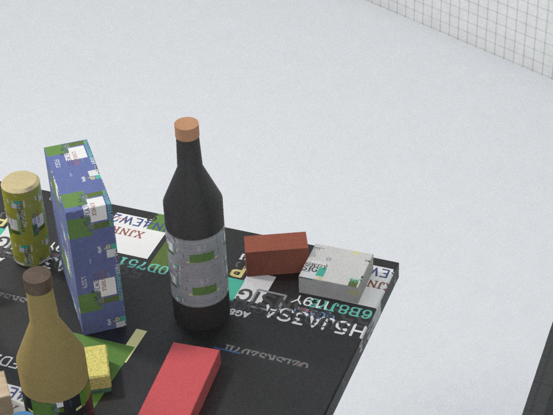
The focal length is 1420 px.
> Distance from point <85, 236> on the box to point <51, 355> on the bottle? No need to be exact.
1 foot
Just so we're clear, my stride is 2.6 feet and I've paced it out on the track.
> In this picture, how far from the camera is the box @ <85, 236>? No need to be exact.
6 feet
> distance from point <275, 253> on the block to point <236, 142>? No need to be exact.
6 feet
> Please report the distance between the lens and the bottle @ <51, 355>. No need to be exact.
5 feet
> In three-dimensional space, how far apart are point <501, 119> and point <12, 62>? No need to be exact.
5 feet
